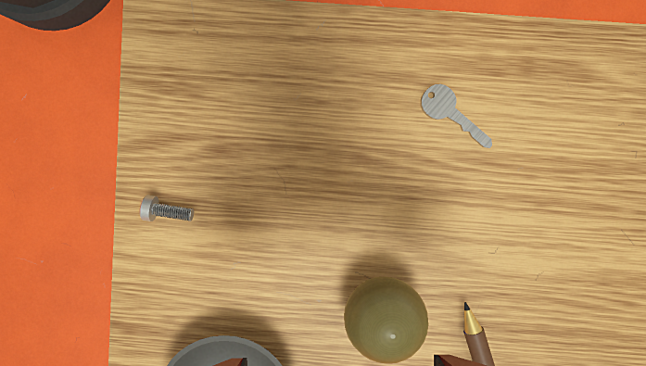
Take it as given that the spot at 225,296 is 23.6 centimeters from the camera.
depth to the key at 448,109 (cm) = 22.8
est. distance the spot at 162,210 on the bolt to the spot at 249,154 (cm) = 5.5
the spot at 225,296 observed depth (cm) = 23.6
